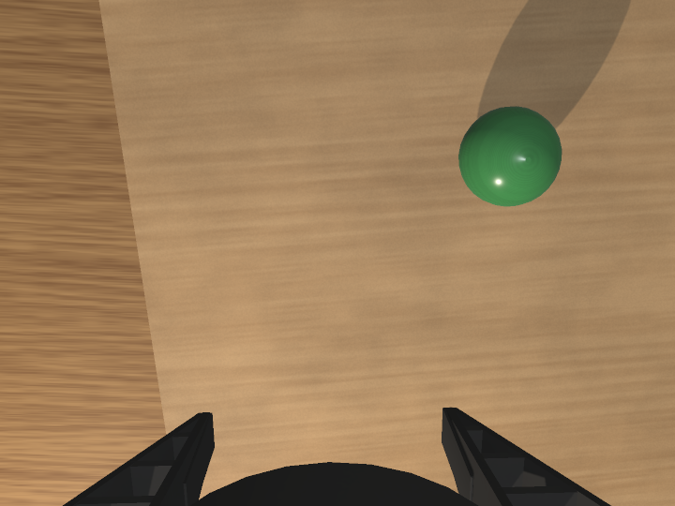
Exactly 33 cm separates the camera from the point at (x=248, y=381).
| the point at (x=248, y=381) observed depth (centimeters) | 33 |
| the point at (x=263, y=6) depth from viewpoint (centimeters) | 28.5 |
